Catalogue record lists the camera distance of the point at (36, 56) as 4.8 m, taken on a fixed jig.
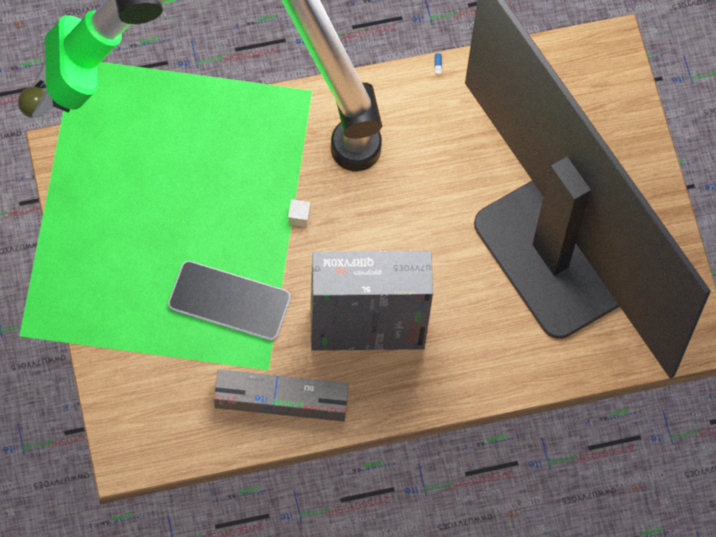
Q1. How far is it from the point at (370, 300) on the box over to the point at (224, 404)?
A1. 0.27 m

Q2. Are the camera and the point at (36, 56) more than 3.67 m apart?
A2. Yes

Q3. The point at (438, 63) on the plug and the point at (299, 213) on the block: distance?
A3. 0.31 m

